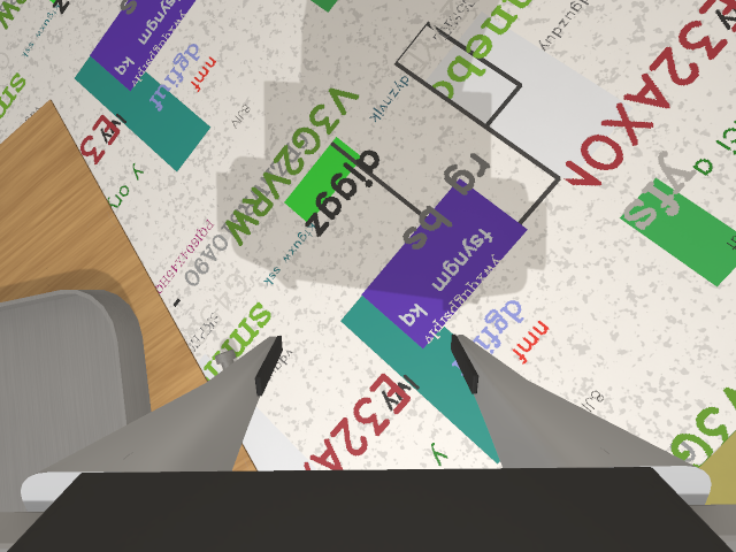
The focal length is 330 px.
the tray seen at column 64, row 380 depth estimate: 18 cm
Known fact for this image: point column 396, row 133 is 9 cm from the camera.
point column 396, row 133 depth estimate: 9 cm
